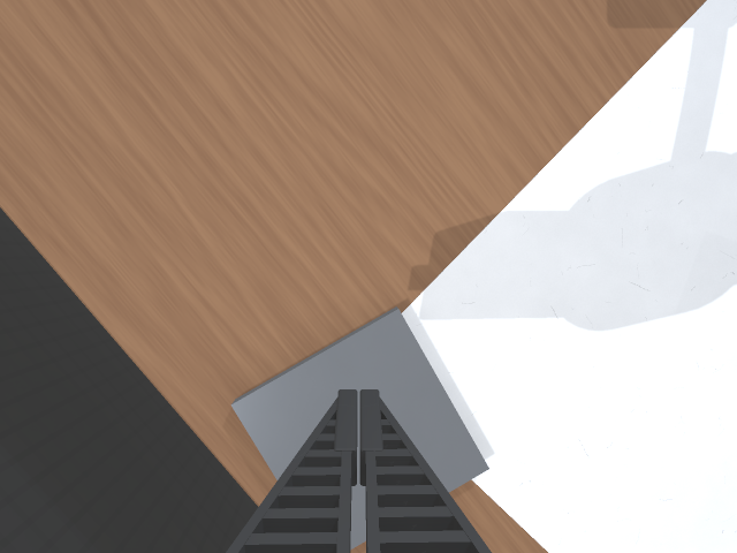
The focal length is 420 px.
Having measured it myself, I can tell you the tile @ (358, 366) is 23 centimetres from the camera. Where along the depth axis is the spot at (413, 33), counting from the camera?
23.1 centimetres.
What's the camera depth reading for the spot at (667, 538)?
25.5 centimetres.
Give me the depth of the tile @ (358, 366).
23 centimetres.
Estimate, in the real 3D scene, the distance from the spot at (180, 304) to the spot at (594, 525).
27.6 centimetres.
